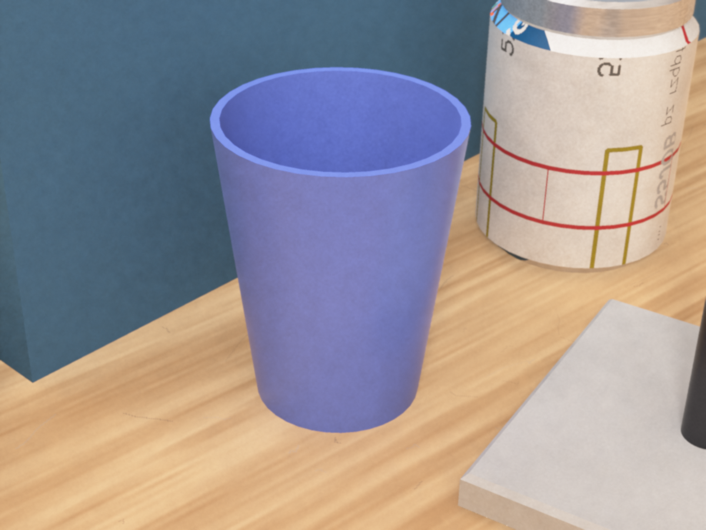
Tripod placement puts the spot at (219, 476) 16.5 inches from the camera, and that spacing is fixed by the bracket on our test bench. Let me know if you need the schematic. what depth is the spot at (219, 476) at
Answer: 16.5 inches
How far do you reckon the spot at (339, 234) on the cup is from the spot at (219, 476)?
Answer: Around 3.7 inches
